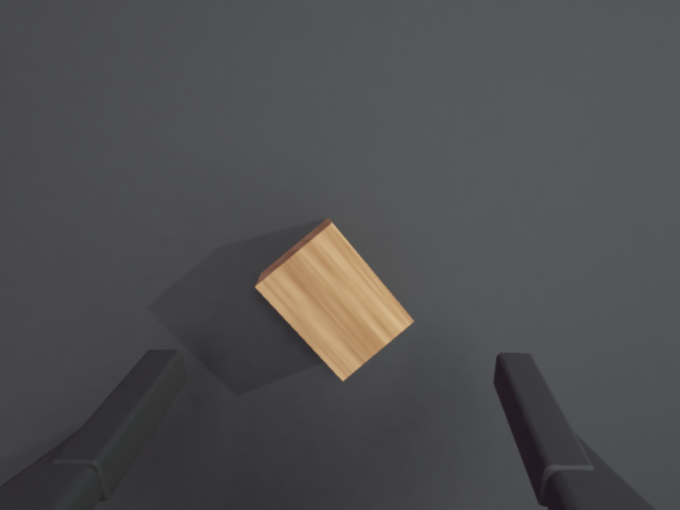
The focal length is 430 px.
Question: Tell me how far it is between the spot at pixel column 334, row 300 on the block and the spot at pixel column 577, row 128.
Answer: 4.4 in.

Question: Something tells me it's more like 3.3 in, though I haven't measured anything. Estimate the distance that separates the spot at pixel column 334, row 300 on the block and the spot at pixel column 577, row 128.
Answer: 4.4 in.

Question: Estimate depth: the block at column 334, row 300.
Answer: 5.4 in.

